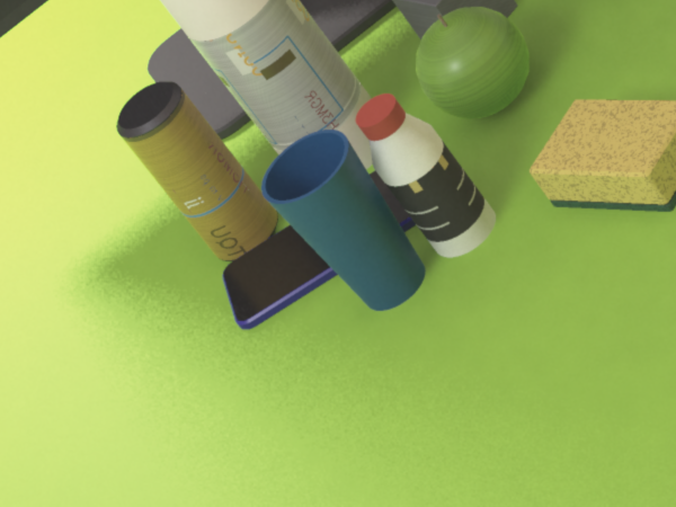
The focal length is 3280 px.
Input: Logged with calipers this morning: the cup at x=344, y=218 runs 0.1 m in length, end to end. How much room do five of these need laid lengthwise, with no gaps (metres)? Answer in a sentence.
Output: That comes to 0.5 m.
